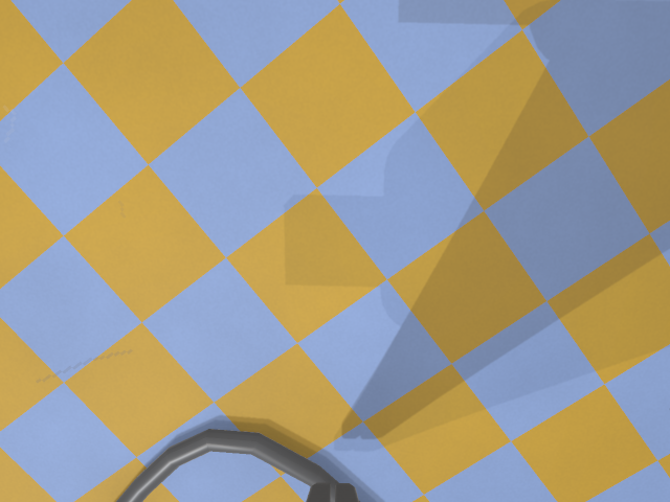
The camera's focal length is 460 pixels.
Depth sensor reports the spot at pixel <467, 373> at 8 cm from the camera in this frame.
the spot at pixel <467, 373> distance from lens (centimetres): 8
